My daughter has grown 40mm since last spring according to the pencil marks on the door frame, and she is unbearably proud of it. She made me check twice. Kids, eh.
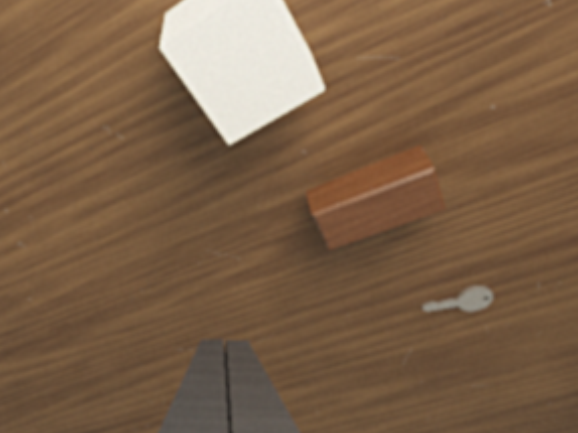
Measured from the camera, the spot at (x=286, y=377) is 419mm away.
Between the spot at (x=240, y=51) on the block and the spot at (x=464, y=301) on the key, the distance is 248mm.
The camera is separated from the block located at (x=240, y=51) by 210mm.
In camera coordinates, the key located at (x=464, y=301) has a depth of 378mm.
